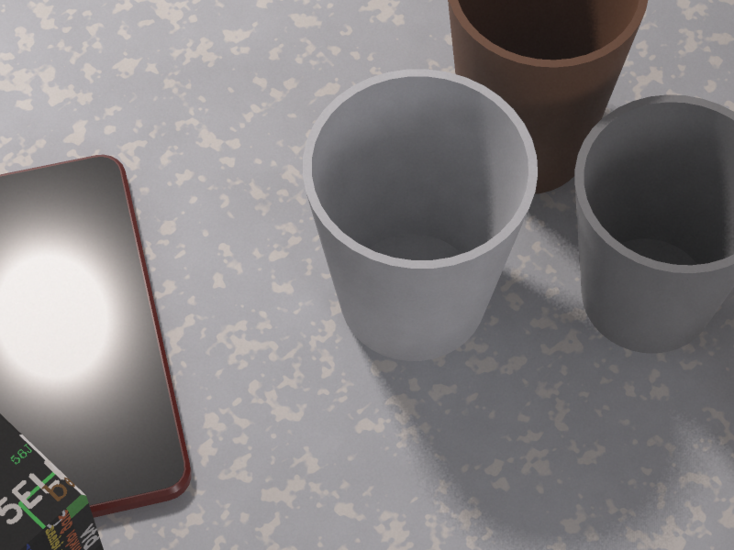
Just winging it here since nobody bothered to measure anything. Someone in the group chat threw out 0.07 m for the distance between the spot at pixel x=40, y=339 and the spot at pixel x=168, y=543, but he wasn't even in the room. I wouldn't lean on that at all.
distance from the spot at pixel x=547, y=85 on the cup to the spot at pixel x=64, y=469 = 0.21 m
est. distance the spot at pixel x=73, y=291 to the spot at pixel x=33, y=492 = 0.21 m
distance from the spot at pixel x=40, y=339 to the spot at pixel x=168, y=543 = 0.09 m
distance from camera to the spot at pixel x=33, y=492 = 0.49 m
